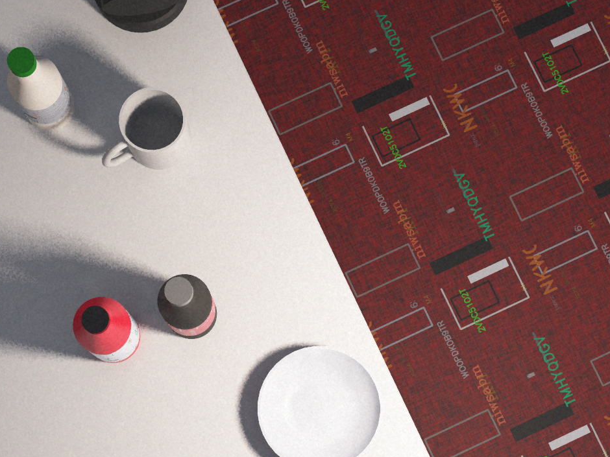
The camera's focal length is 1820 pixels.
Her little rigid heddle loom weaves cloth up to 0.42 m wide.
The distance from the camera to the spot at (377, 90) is 2.83 m.
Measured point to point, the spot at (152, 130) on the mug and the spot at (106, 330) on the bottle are 0.31 m apart.
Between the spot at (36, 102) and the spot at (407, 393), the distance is 0.93 m.
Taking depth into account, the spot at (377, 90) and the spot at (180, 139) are 0.78 m apart.
